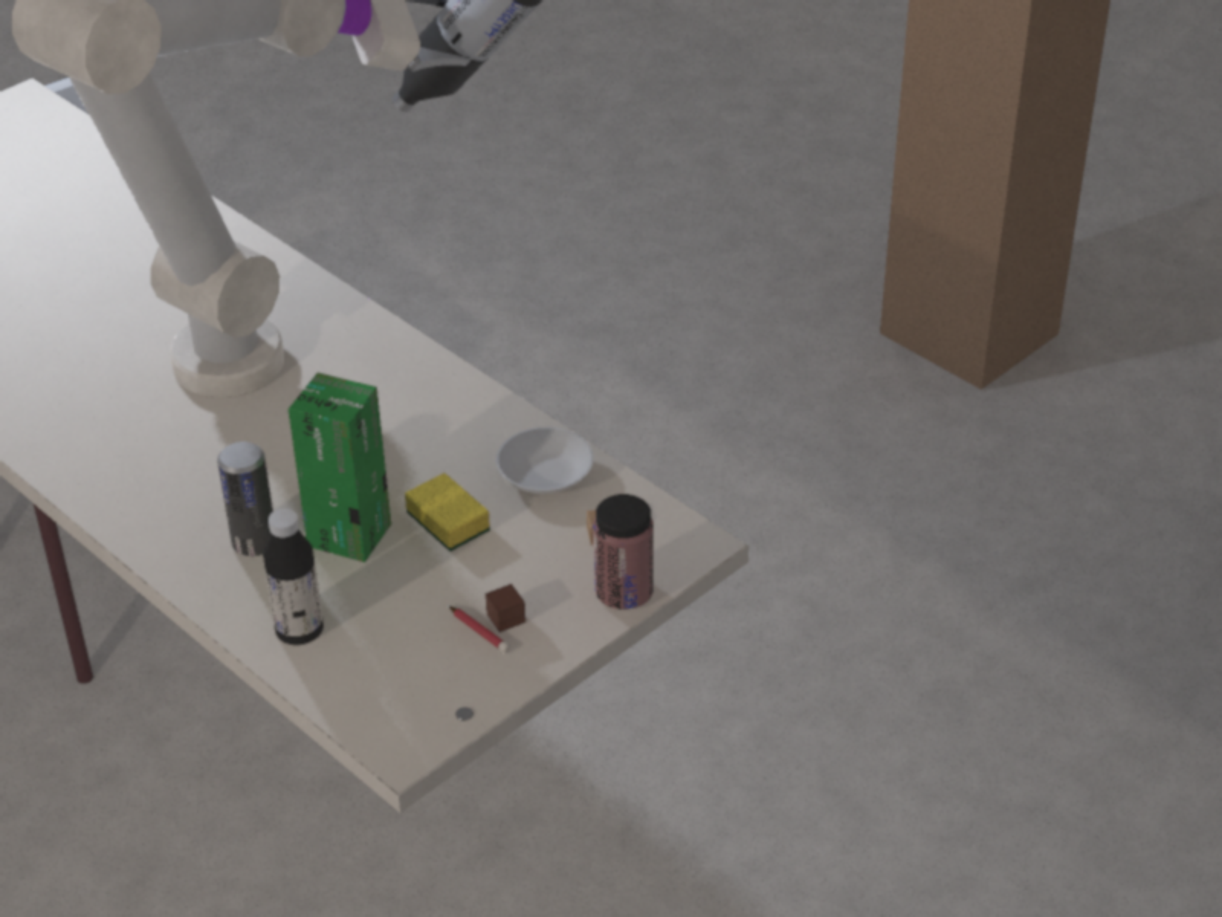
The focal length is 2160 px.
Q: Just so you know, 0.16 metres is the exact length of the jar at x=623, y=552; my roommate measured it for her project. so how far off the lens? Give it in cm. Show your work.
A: Real span ~ 16.0 cm (from the question)
Edge pixels: (623, 494), (623, 609)
Apparent span = 609 - 494 = 115 px
Depth = focal length * real span / apparent span = 2160 * 16.0 / 115 = 300.5 cm
